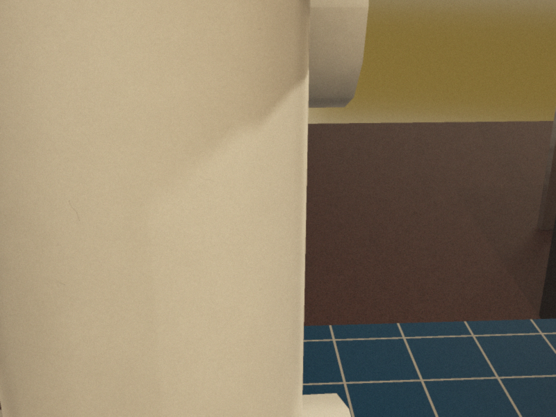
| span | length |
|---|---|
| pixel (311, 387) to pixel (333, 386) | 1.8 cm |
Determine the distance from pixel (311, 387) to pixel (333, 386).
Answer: Straight line: 1.8 cm.
